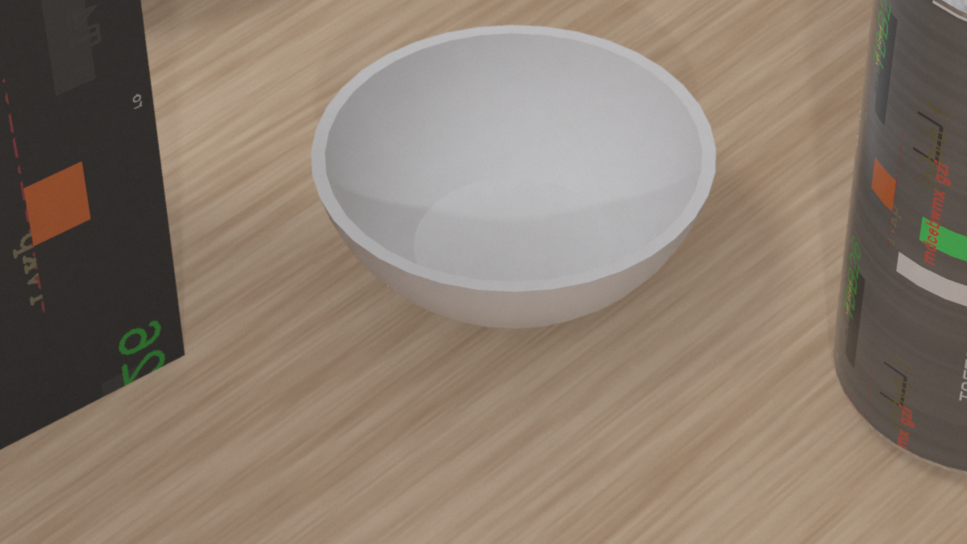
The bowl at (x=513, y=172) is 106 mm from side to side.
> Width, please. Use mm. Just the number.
106
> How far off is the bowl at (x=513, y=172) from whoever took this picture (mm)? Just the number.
740
